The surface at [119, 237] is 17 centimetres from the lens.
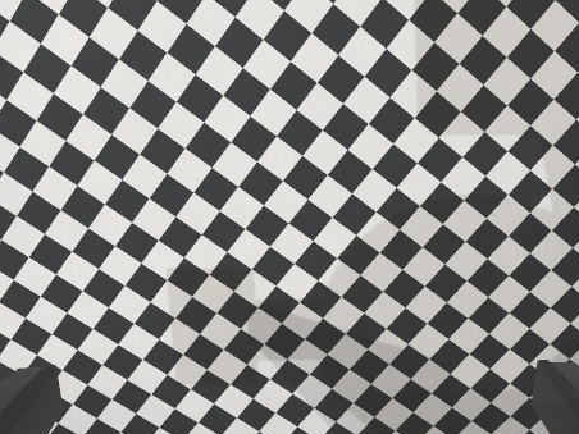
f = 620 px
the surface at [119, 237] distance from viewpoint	17 centimetres
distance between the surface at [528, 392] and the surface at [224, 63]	13.3 centimetres
